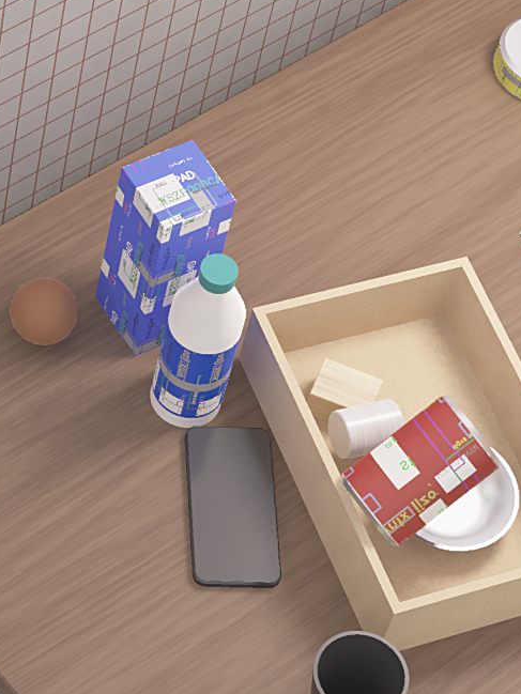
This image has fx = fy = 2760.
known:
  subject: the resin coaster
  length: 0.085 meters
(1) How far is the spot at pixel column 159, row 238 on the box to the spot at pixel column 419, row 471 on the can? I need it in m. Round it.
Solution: 0.3 meters
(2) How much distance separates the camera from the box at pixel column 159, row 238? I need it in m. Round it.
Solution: I'd estimate 2.2 meters.
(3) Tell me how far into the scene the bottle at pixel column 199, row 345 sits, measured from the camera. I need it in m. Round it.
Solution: That's 2.2 meters.
